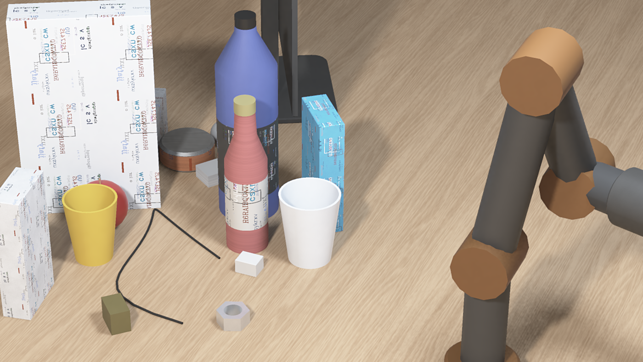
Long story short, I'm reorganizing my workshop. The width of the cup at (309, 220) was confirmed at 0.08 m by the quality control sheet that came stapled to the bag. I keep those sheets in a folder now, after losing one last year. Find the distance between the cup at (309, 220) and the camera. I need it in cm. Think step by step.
Real span ≈ 8.0 cm (as stated)
Endpoints: (282, 218), (336, 227)
Span in pixels = √((336 - 282)² + (227 - 218)²) = 55 px
Focal length ≈ 1650 px
Depth = focal length · real span / span in pixels = 1650 · 8.0 / 55 = 240.0 cm
